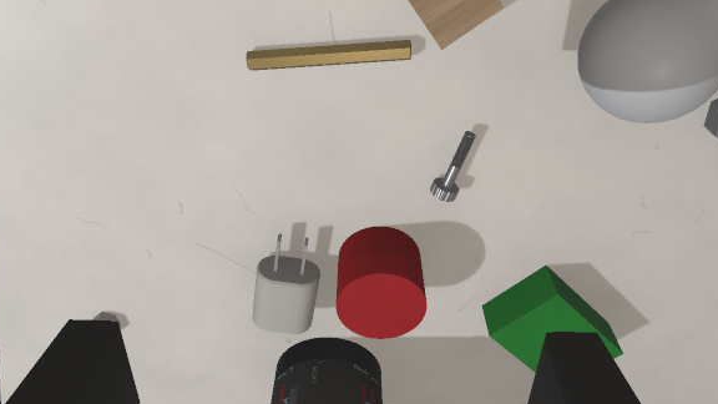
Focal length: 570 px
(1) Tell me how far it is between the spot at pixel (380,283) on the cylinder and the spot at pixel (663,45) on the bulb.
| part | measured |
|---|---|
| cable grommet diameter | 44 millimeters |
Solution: 139 millimeters
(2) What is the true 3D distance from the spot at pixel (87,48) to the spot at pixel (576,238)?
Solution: 233 millimeters
